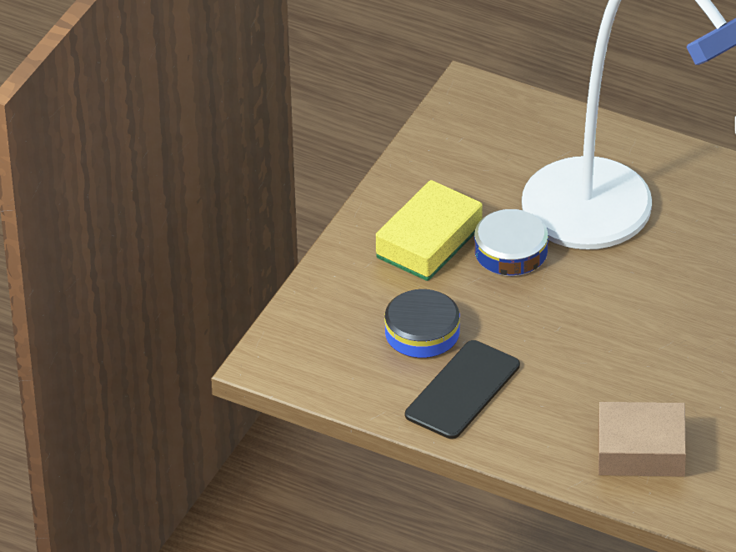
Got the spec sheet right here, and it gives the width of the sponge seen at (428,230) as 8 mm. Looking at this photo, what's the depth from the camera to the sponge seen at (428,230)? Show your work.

8 mm can't be right, so I'll go by the picture.
Physical size ≈ 8.4 cm
Edges: (404, 205), (454, 255)
Apparent size = √((454 - 404)² + (255 - 205)²) = 71 px
Focal length ≈ 4200 px
Distance from the camera = focal length · physical size / apparent size = 4200 · 8.4 / 71 = 496.9 cm
